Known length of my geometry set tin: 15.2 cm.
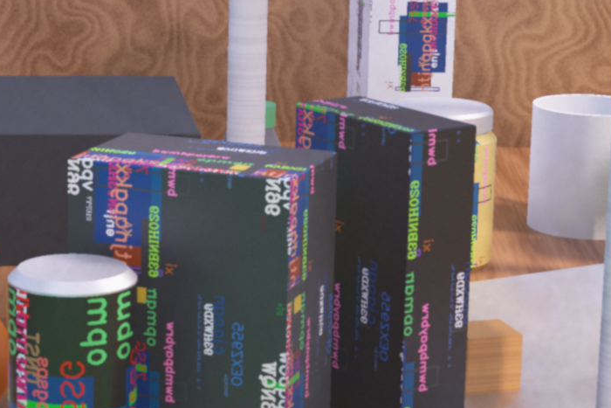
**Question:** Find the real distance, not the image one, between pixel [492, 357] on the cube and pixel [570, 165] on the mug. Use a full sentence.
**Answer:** A string stretched from pixel [492, 357] on the cube to pixel [570, 165] on the mug would measure 40.5 cm.

